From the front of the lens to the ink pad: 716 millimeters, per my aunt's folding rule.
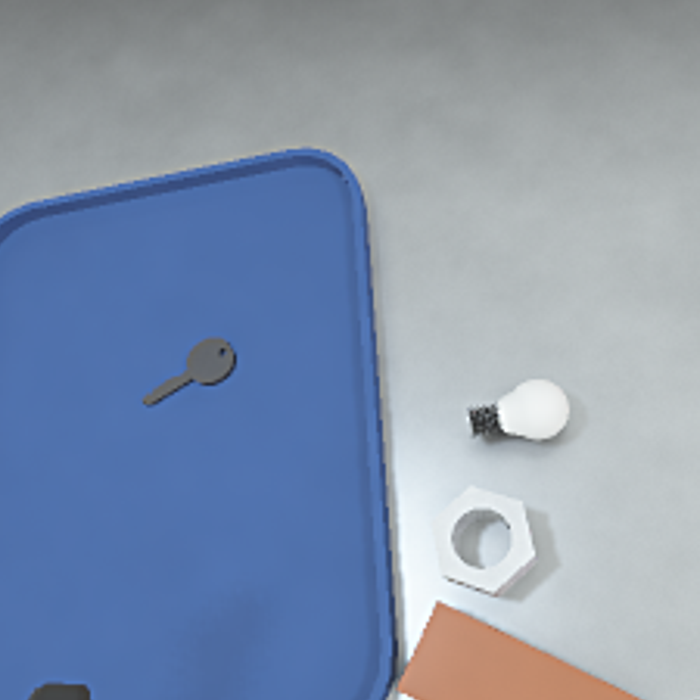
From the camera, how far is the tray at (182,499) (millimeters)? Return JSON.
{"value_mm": 375}
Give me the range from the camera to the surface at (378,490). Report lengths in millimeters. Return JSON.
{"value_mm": 342}
